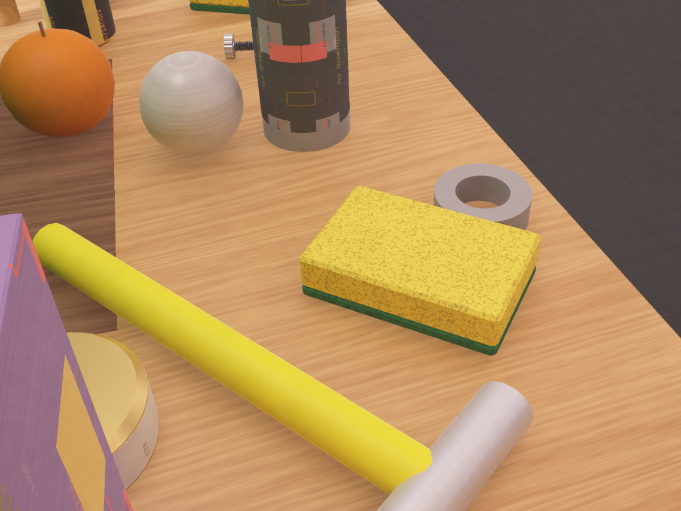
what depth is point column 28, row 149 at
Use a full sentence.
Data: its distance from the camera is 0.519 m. The distance between the lens and point column 28, row 149 is 0.519 m.
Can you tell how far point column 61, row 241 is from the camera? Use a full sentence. The distance from the camera to point column 61, row 241 is 0.413 m.
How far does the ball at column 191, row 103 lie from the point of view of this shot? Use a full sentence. The ball at column 191, row 103 sits 0.464 m from the camera.
